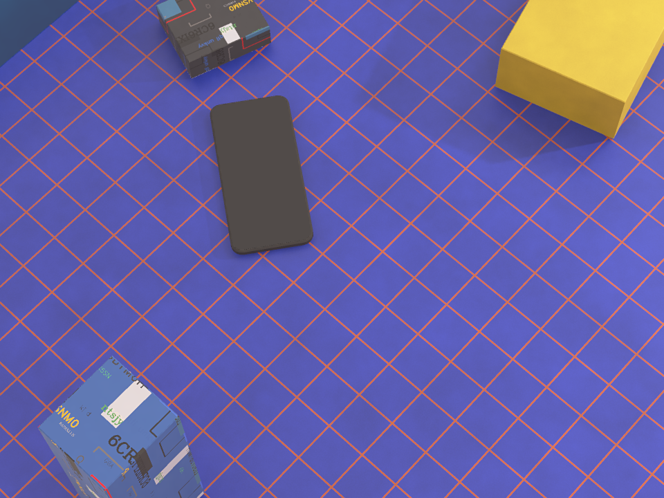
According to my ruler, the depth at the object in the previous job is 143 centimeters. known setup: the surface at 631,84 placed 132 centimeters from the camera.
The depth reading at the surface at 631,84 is 132 centimeters.
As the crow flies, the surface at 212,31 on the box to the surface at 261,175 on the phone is 15 centimeters.
